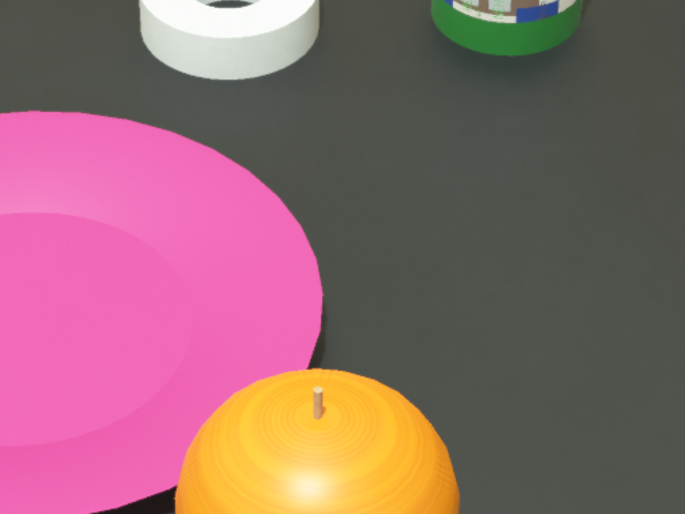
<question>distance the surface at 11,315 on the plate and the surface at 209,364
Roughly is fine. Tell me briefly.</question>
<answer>Approximately 7 centimetres.</answer>
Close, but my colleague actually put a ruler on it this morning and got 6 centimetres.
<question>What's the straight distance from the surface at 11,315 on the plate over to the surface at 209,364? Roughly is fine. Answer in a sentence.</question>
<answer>I get 6 centimetres.</answer>
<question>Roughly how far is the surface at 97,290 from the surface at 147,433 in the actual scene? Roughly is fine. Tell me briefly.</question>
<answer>6 centimetres</answer>
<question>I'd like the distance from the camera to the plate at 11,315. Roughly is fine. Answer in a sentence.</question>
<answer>The depth is 72 centimetres.</answer>
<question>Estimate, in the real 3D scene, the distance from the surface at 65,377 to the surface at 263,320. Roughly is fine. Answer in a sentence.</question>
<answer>It comes to 6 centimetres.</answer>
